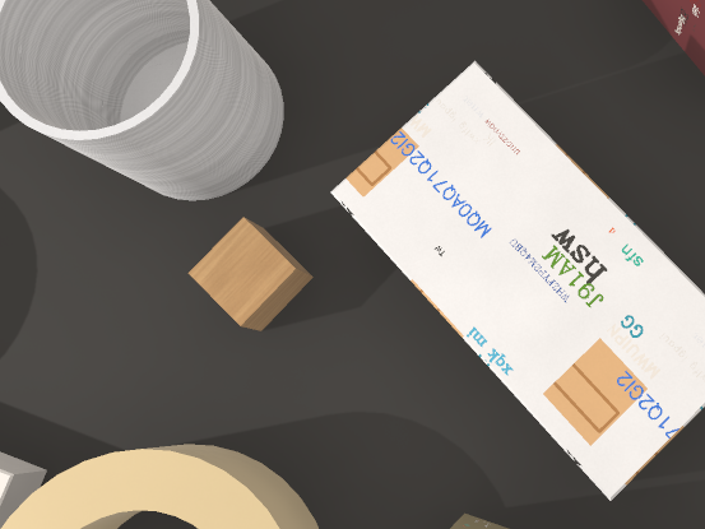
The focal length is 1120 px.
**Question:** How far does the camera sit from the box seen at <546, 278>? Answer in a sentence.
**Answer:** It's 369mm away.

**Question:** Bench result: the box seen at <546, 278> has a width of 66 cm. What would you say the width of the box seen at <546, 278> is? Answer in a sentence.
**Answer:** About 66mm, going by the photo. Is 66 cm a typo?

